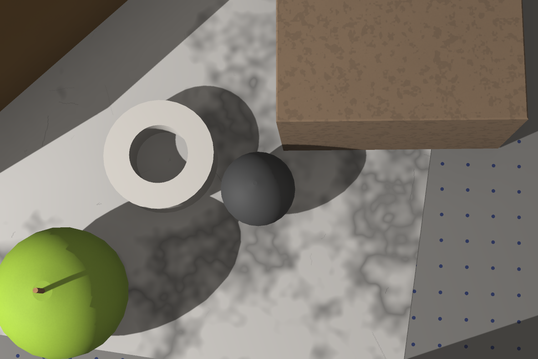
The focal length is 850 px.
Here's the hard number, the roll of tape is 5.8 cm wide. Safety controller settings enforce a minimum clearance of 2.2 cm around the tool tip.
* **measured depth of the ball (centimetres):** 40.9
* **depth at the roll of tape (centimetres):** 43.4
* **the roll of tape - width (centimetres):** 5.8
